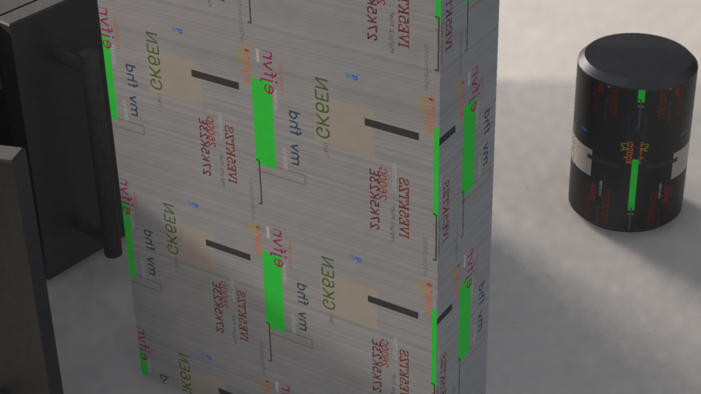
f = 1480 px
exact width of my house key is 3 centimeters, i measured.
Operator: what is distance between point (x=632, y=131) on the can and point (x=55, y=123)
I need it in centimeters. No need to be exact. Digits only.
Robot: 35
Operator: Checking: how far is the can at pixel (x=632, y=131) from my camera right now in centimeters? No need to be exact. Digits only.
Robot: 91
